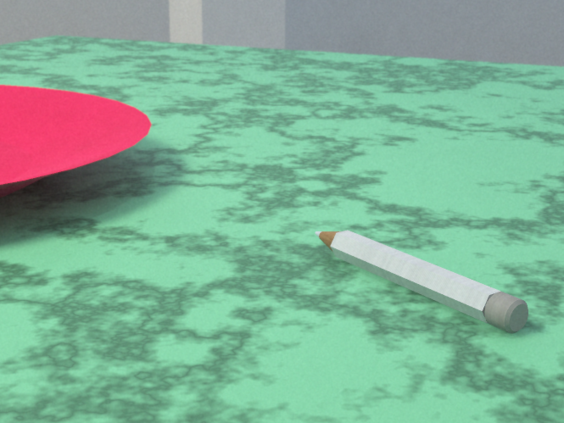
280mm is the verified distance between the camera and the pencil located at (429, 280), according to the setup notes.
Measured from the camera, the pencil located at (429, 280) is 280mm away.
